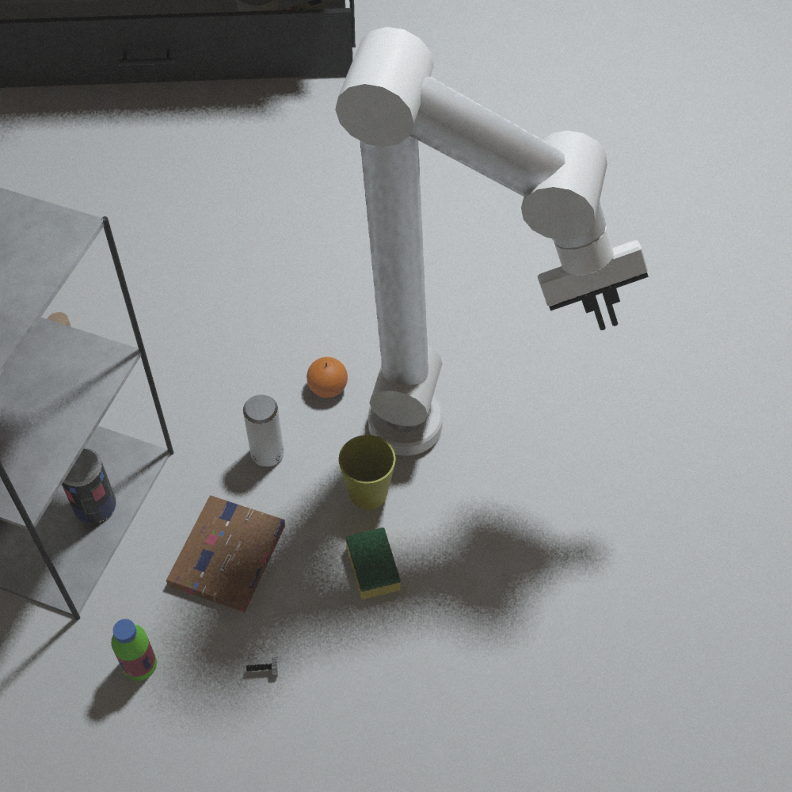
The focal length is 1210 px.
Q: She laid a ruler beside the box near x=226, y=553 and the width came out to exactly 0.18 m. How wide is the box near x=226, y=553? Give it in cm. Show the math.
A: True size = 18.0 cm (your figure)
No estimate is needed, so the answer is 18.0 cm.
